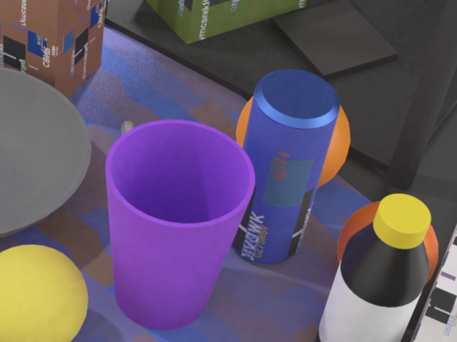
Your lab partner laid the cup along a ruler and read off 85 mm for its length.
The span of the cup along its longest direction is 85 mm.
